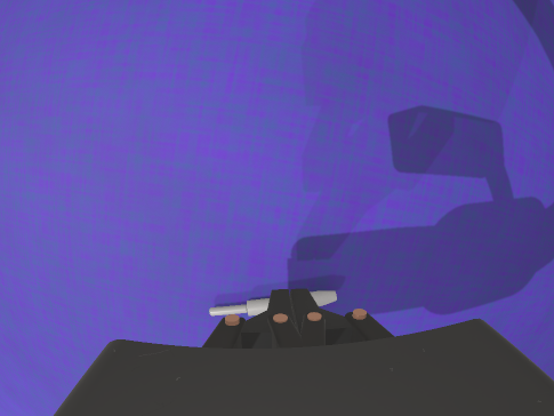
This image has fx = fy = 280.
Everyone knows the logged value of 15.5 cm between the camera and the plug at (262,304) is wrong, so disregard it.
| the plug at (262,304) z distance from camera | 11.8 cm |
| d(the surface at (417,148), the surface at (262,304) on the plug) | 9.9 cm |
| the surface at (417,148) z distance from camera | 11.3 cm |
